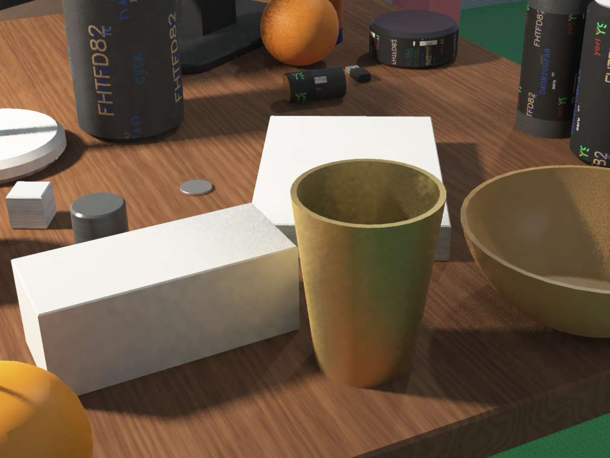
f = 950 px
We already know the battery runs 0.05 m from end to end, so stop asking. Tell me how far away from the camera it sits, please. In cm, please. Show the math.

Real size = 5.0 cm (from the question)
Edge pixels: (283, 88), (345, 81)
Size in the image = √((345 - 283)² + (88 - 81)²) = 62 px
Depth = focal length × real size / size in the image = 950 × 5.0 / 62 = 76.6 cm
